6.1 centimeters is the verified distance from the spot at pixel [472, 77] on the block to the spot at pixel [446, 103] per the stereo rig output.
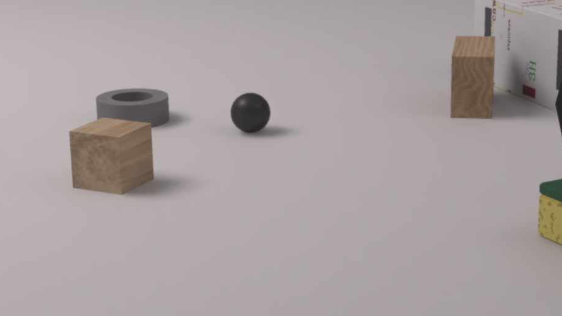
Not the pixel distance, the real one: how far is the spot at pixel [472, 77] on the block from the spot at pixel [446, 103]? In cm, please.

6.1 centimeters

